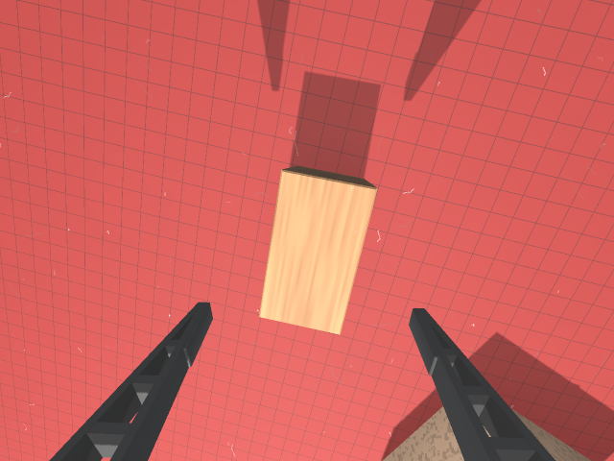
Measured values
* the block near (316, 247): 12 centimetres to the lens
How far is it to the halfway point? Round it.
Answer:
6 centimetres.
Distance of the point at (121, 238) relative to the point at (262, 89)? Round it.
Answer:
14 centimetres.
